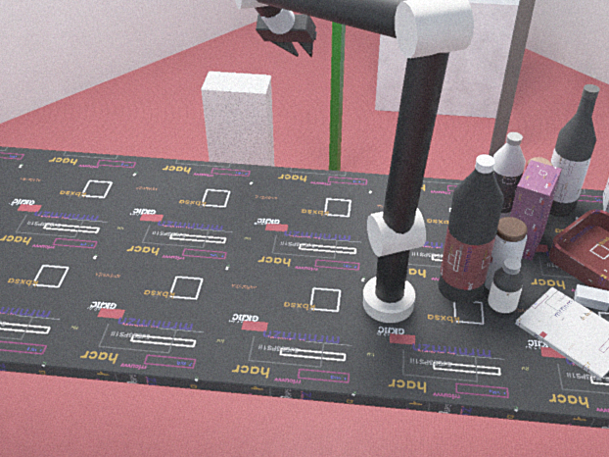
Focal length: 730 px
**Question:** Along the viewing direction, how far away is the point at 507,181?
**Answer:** Approximately 151.5 centimetres.

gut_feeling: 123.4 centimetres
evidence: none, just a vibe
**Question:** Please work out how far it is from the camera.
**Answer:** Approximately 151.5 centimetres.

